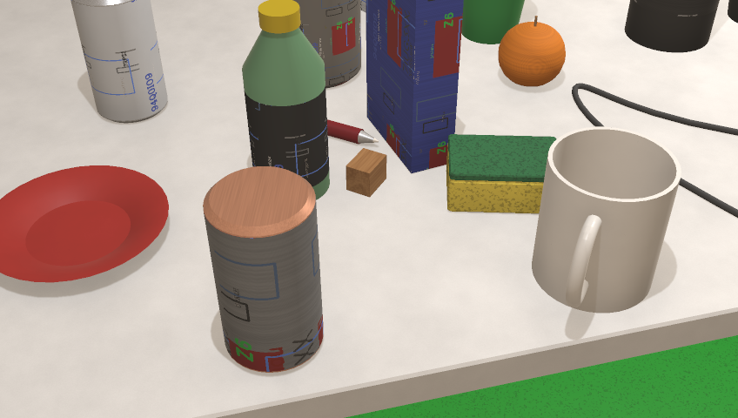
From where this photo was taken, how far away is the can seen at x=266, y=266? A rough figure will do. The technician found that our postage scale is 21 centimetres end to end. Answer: The depth is 49 centimetres.
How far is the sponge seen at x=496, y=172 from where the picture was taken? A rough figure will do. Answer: Approximately 66 centimetres.
